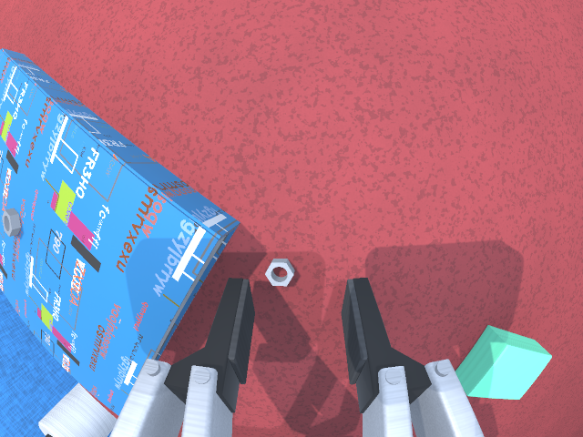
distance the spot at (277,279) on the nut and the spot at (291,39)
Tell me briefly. It comes to 9.5 centimeters.
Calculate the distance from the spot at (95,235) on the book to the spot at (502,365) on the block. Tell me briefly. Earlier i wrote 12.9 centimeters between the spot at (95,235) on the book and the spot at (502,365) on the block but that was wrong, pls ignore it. Around 18.6 centimeters.
